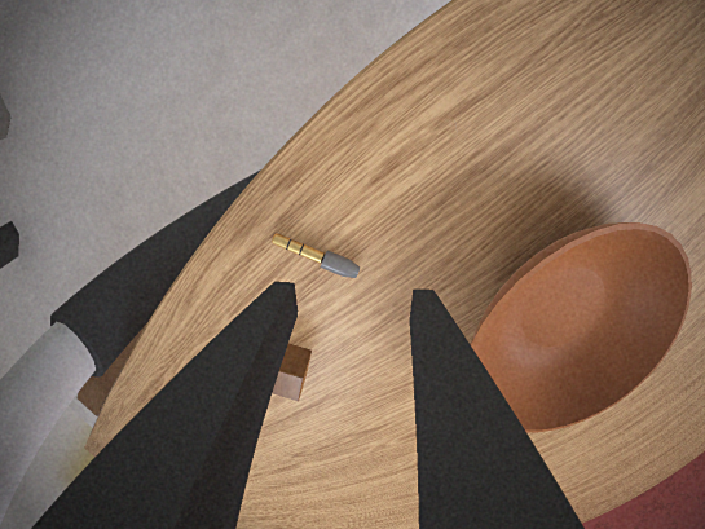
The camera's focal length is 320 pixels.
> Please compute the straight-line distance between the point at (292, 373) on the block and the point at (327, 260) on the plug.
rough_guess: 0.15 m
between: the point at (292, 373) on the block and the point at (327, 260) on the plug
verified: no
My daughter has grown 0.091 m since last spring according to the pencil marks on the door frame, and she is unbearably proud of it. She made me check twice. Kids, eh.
approximately 0.079 m
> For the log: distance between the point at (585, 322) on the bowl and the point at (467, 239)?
approximately 0.111 m
